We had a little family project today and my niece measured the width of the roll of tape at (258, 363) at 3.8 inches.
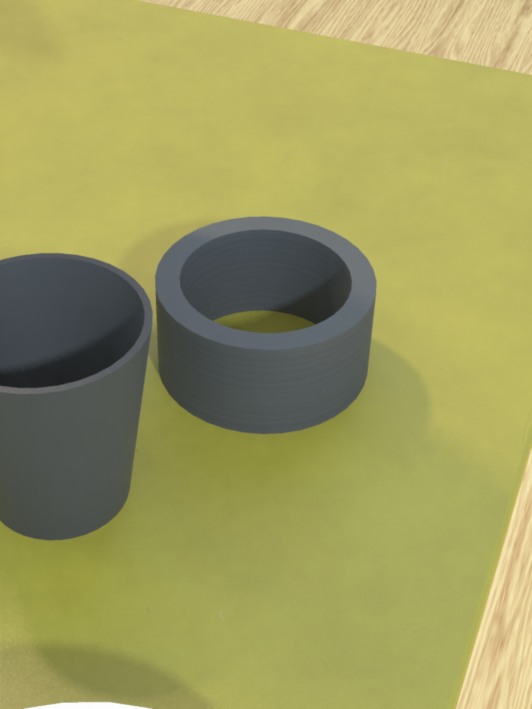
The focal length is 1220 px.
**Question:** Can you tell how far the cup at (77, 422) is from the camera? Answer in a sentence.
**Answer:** The camera is separated from the cup at (77, 422) by 17.5 inches.

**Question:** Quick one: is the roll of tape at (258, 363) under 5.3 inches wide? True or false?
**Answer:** True

